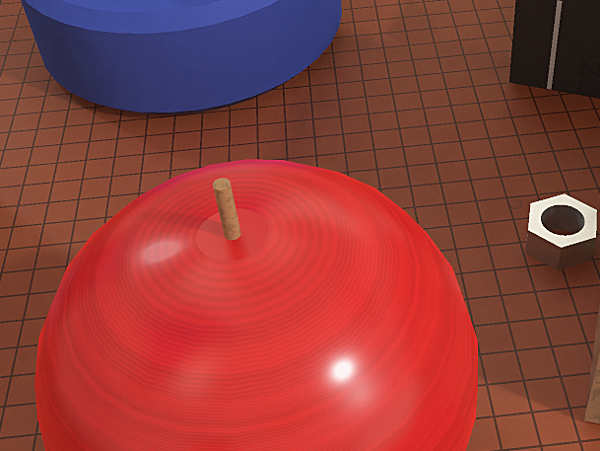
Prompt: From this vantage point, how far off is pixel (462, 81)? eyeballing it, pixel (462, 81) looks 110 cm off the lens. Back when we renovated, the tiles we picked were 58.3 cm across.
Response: About 27.1 cm from the camera.

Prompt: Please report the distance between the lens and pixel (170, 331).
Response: Approximately 12.7 cm.

